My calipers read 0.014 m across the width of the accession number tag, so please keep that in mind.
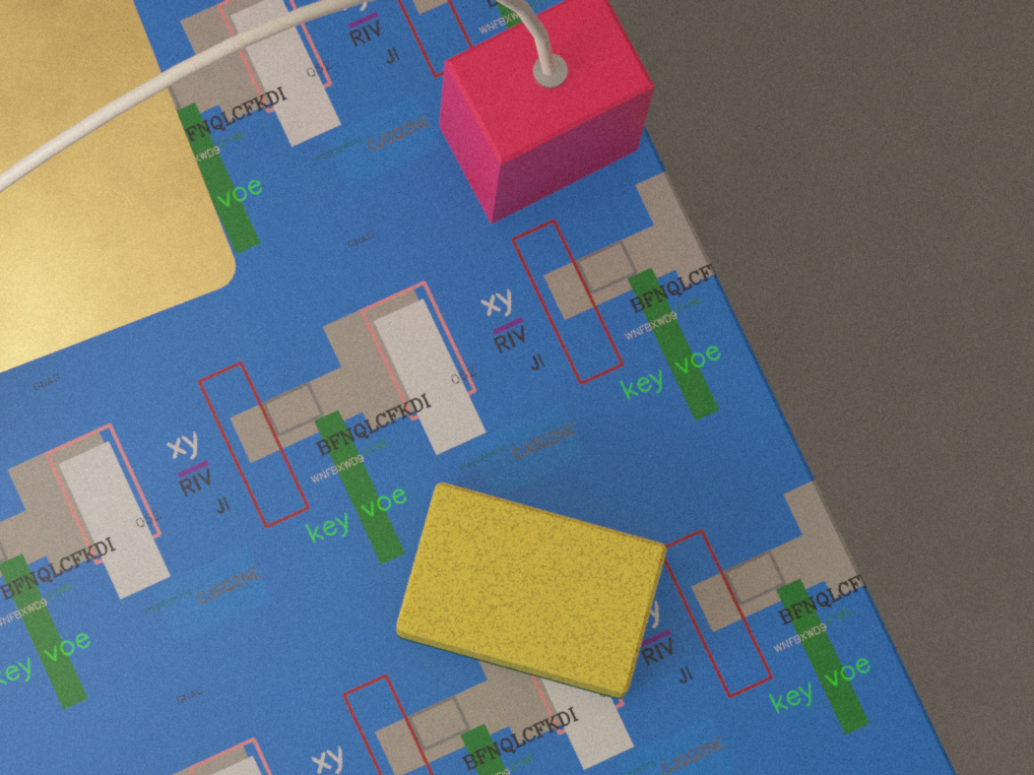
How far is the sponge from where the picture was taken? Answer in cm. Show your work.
True size ≈ 7.5 cm
Edge pixels: (509, 669), (552, 513)
Size in the image = √((552 − 509)² + (669 − 513)²) = 162 px
Focal length ≈ 4950 px
Depth = focal length × true size ÷ size in the image = 4950 × 7.5 ÷ 162 = 229.2 cm
